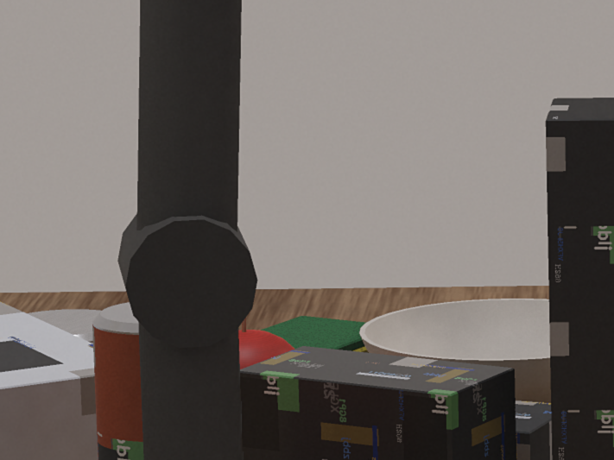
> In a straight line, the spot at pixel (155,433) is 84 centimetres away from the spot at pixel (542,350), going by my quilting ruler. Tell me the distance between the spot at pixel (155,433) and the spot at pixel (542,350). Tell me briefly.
The stated value is 84 centimetres.
